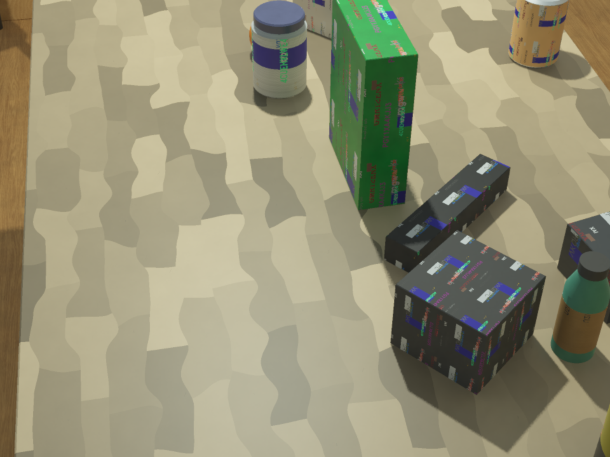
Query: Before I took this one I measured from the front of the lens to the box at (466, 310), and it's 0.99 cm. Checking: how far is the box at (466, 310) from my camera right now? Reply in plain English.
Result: Roughly 0.995 metres. The 0.99 cm figure must have the wrong number or unit.
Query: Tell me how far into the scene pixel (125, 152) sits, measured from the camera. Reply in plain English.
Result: It's roughly 1.333 metres from the lens.
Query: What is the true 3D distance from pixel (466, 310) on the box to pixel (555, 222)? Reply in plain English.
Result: Somewhere around 0.293 metres.
